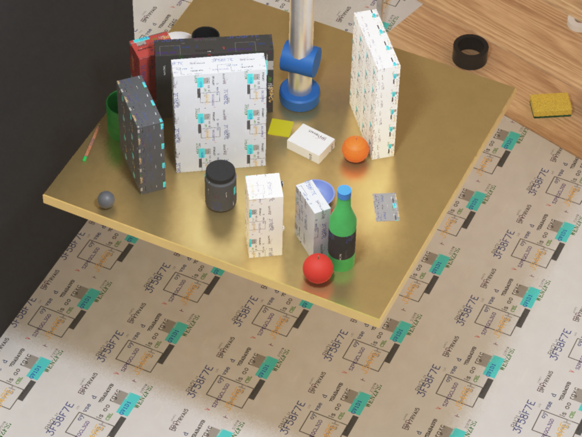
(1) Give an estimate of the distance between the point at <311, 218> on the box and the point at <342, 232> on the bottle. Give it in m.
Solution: Somewhere around 0.08 meters.
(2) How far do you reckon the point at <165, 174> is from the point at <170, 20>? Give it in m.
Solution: It comes to 1.54 meters.
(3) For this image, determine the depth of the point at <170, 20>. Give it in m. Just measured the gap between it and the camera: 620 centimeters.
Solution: It's 6.2 meters away.
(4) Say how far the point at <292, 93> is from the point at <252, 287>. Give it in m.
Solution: 0.74 meters
